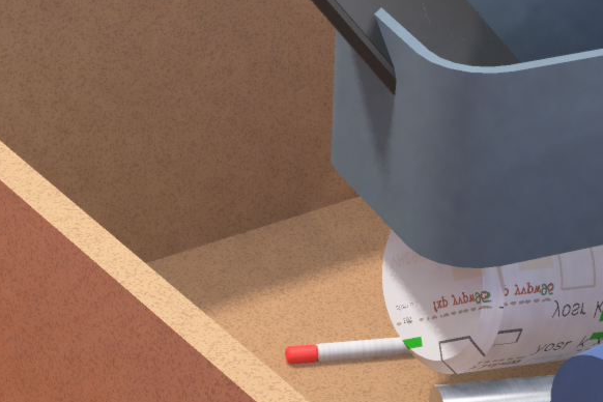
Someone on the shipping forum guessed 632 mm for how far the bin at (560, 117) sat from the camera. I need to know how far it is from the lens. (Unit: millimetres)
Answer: 969
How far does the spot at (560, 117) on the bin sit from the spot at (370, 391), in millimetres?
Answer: 180
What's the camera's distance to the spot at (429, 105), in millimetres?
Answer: 964
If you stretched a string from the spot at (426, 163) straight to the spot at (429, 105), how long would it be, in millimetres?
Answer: 24
